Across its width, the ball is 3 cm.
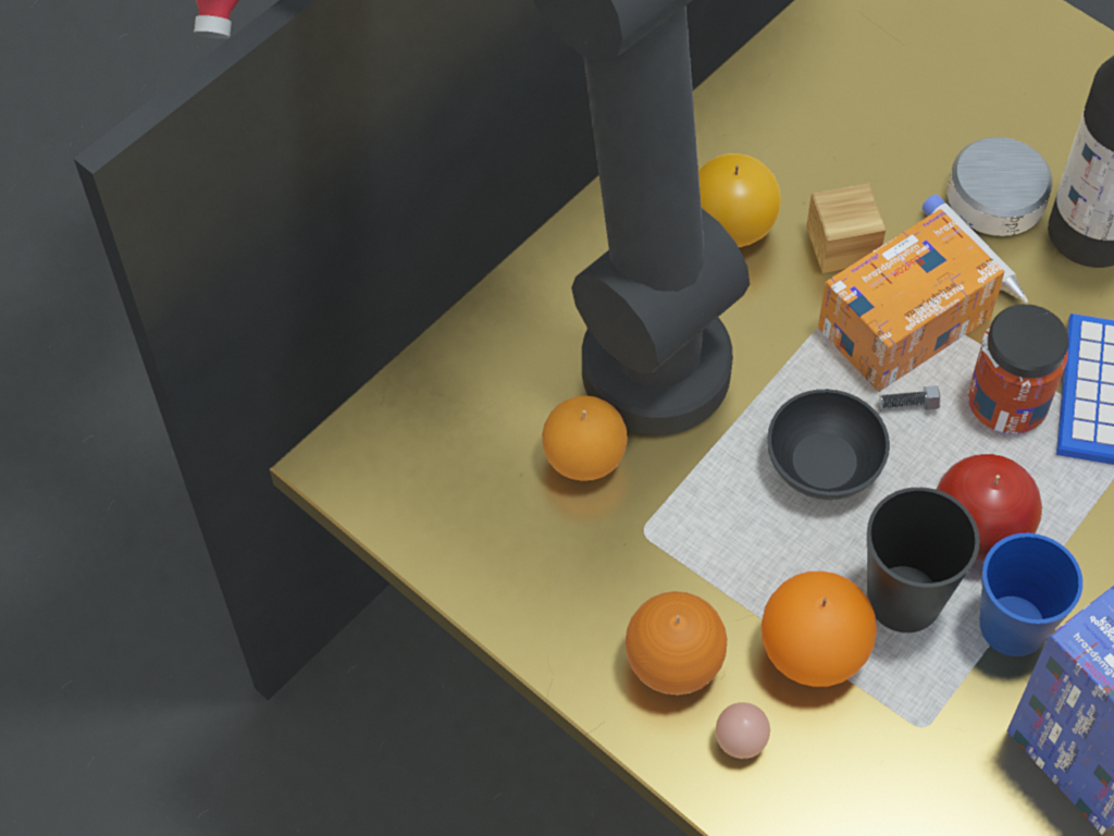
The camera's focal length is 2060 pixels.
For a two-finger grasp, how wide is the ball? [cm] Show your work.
Physical span = 3.0 cm (given)
There's nothing to calculate: the width is 3.0 cm.
